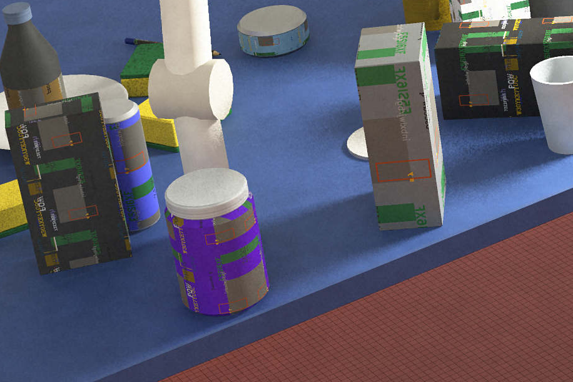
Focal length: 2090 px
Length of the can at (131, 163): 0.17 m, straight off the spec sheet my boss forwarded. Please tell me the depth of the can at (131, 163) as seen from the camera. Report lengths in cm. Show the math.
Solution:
True size ≈ 17.0 cm (from the question)
Edges: (118, 98), (146, 229)
Size in pixels = √((146 - 118)² + (229 - 98)²) = 134 px
Distance from the camera = focal length · true size / size in pixels = 2090 · 17.0 / 134 = 265.1 cm
